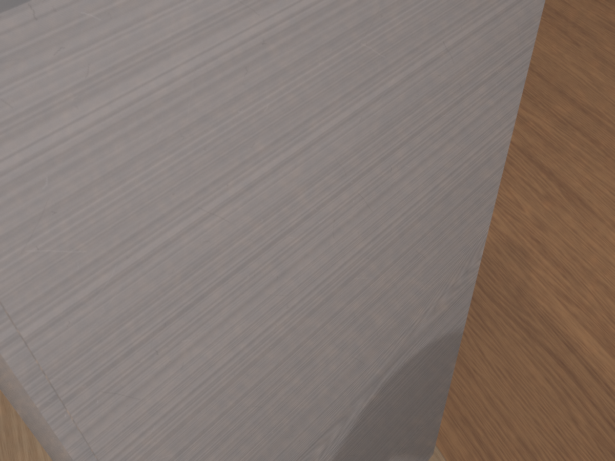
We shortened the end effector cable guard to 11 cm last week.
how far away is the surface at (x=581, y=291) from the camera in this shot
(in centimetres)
Approximately 169.6cm.
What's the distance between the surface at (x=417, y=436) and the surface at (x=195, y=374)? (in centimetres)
Approximately 39.4cm.
